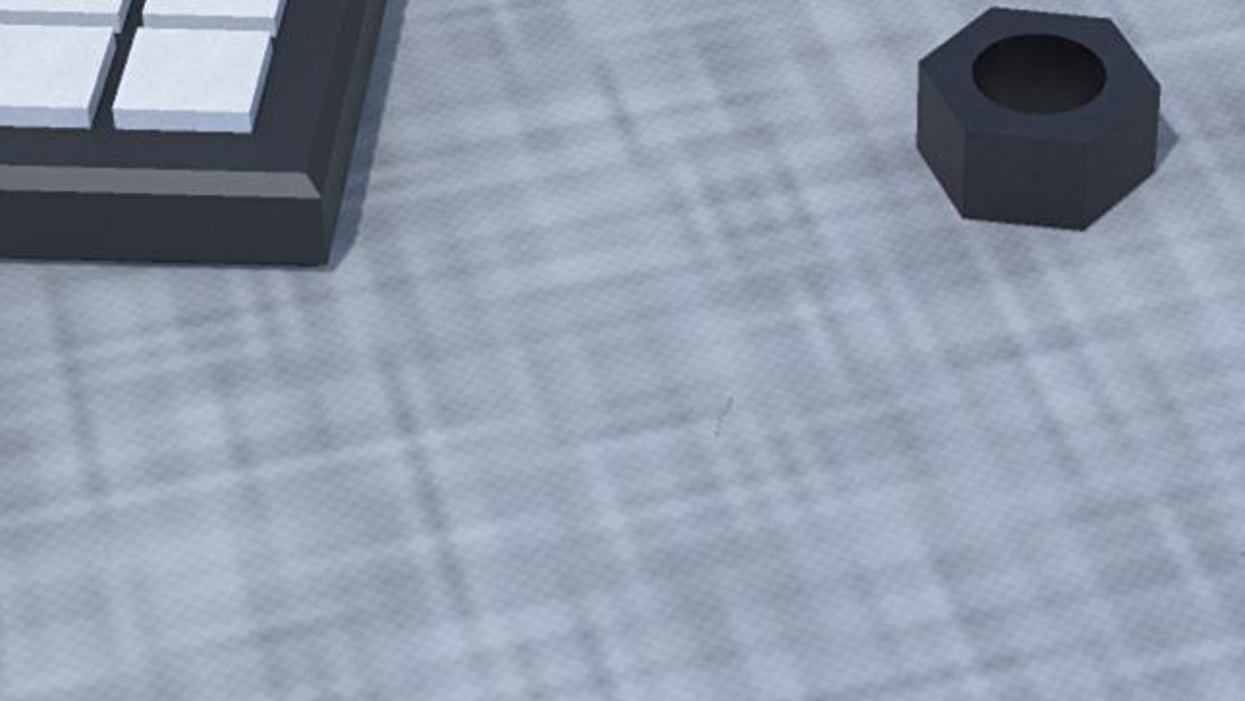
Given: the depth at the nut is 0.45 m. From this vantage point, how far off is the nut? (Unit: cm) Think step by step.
Depth = 45.0 cm (as stated)
So the depth is 45.0 cm.
